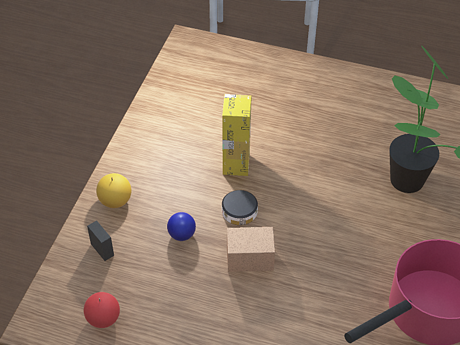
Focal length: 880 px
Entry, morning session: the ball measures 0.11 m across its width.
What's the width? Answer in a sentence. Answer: The width across the ball works out to 0.11 m.
